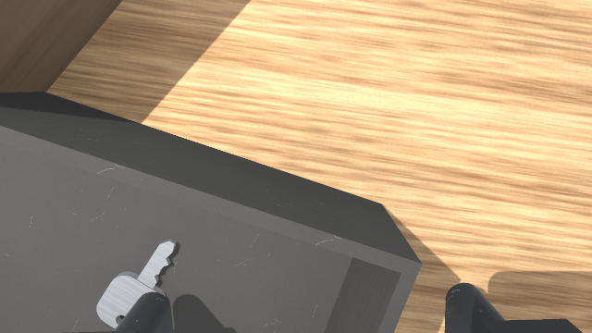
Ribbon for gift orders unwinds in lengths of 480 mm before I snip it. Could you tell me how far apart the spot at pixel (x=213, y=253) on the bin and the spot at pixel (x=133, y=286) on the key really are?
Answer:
29 mm
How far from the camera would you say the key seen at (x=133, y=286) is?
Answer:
152 mm
